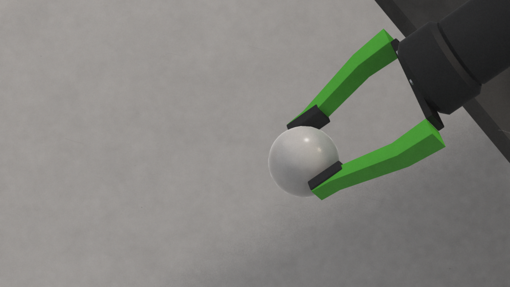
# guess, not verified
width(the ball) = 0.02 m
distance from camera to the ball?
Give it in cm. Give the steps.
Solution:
Actual size ≈ 4.5 cm
Endpoints: (274, 141), (319, 173)
Apparent size = √((319 − 274)² + (173 − 141)²) = 55 px
Focal length ≈ 1590 px
Distance = focal length × actual size ÷ apparent size = 1590 × 4.5 ÷ 55 = 130.1 cm
